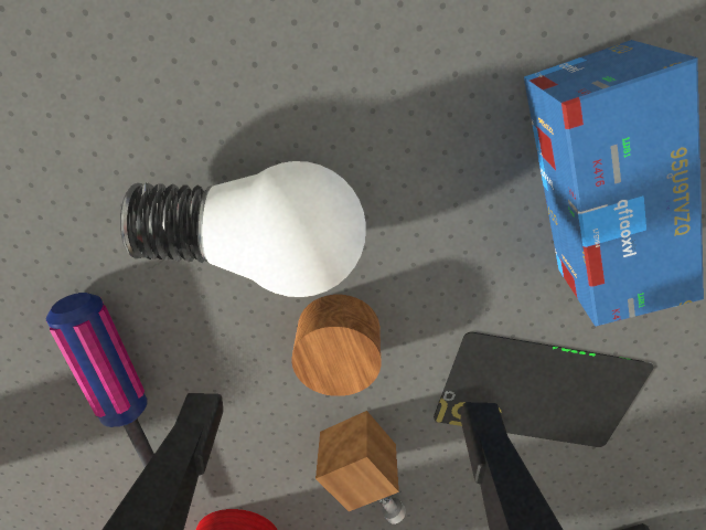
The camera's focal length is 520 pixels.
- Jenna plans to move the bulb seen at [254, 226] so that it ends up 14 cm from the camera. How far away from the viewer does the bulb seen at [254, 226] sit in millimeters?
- 154 millimetres.
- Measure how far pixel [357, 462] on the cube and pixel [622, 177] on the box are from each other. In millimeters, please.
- 153 millimetres.
